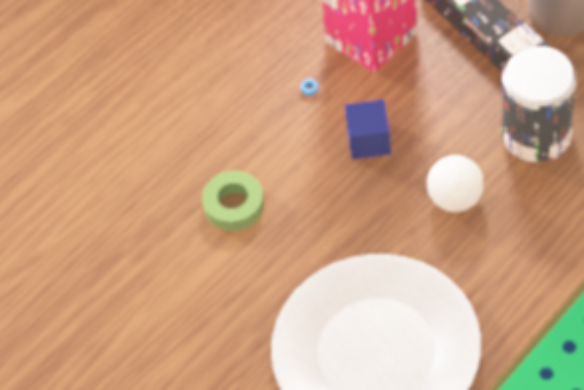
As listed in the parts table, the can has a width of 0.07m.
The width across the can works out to 0.07m.
